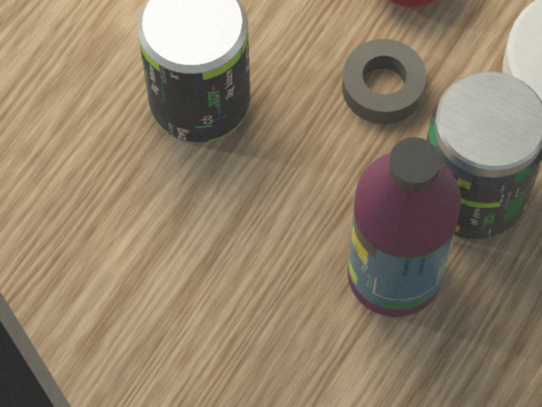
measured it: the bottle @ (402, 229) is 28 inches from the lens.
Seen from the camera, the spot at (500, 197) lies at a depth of 30.2 inches.
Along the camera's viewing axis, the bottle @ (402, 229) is 28 inches out.
